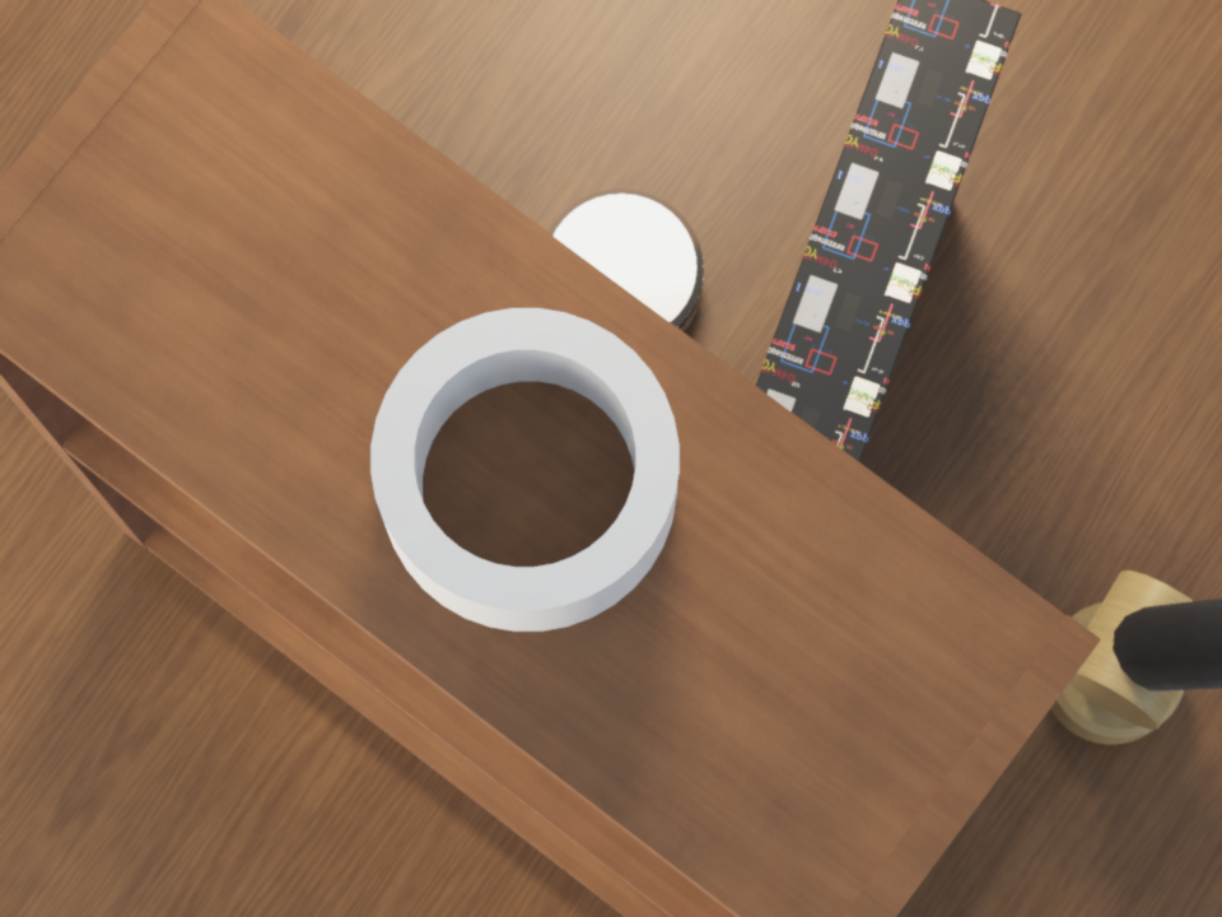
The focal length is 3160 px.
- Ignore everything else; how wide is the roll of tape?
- My estimate is 10.5 cm.
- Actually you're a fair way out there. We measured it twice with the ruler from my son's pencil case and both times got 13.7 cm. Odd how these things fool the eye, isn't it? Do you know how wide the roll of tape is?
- 13.7 cm wide.
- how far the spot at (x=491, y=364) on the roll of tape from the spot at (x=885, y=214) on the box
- It comes to 41.6 cm.
